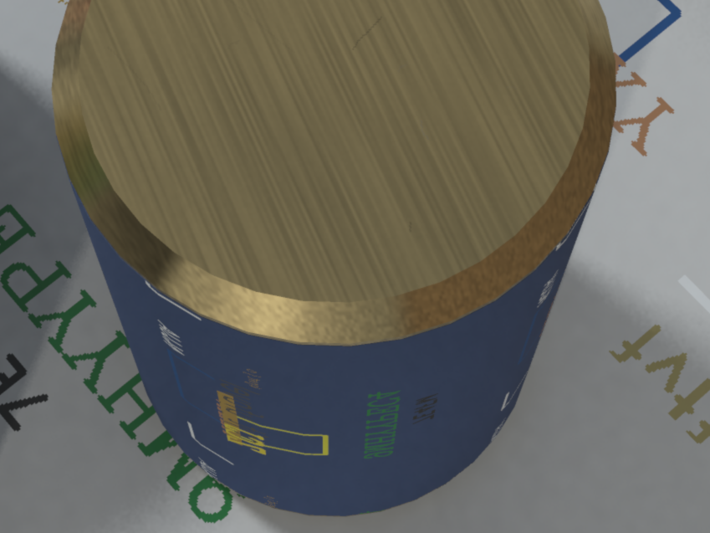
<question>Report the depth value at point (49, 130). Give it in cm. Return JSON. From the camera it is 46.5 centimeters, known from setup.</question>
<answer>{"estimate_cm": 46.5}</answer>
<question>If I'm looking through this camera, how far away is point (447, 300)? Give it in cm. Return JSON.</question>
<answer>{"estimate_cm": 29.3}</answer>
